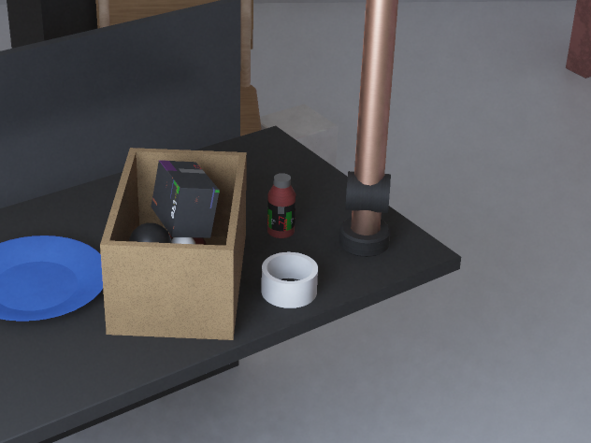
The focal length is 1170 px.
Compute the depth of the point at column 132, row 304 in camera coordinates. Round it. The depth of the point at column 132, row 304 is 6ft.
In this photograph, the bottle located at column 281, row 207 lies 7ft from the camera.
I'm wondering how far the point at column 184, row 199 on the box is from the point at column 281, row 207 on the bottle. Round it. Taking depth into account, the point at column 281, row 207 on the bottle and the point at column 184, row 199 on the box are 1ft apart.
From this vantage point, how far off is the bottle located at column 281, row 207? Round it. The bottle located at column 281, row 207 sits 7ft from the camera.
